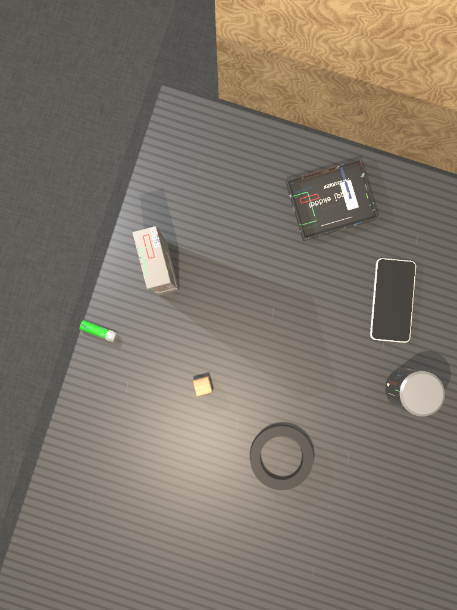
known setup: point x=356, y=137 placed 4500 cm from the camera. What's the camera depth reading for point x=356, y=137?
Roughly 212.3 cm. The 4500 cm figure must have the wrong number or unit.
